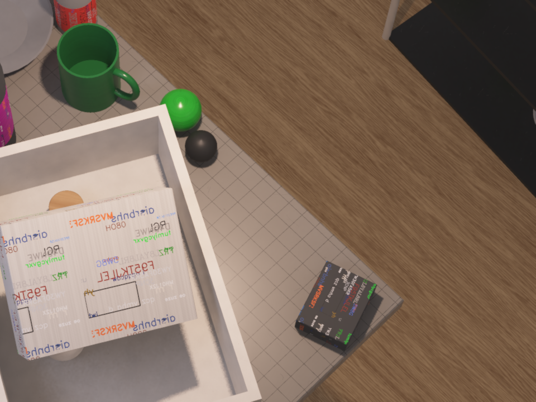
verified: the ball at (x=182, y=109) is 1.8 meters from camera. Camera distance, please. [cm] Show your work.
Distance ≈ 180.0 cm (from the question)
Answer: 180.0 cm
